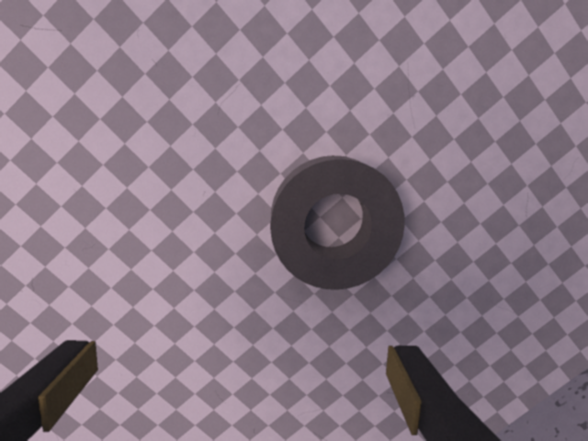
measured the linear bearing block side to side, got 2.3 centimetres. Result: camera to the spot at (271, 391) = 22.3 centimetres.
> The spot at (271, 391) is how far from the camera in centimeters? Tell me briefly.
The distance between the lens and the spot at (271, 391) is 22.3 centimetres.
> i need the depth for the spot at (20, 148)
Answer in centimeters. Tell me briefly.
The z-distance from the camera to the spot at (20, 148) is 18.2 centimetres.
